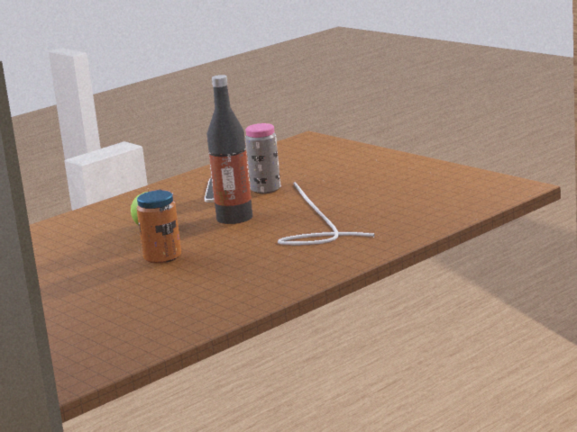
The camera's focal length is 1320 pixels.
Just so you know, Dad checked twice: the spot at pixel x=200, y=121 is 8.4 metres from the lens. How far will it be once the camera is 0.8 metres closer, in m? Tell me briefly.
That comes to 7.6 metres.

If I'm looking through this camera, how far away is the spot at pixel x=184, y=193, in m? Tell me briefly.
3.5 metres.

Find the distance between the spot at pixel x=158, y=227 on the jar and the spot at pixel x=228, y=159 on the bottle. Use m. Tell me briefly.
I get 0.29 metres.

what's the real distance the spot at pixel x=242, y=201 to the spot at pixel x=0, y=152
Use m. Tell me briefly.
It comes to 1.08 metres.

